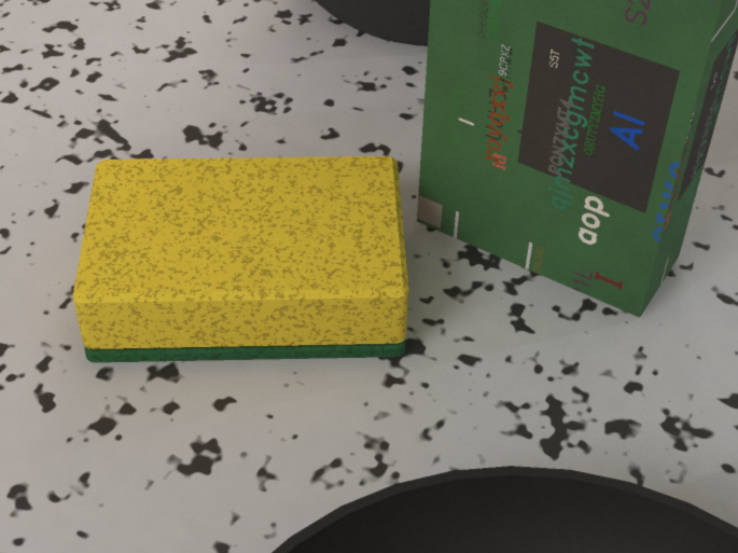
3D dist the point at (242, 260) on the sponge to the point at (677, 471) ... 15.4 centimeters.
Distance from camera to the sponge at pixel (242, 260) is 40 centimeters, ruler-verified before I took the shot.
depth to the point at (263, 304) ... 39.2 centimeters.
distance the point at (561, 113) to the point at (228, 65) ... 18.8 centimeters.
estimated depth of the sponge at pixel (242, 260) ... 40 centimeters.
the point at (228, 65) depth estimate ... 52.8 centimeters.
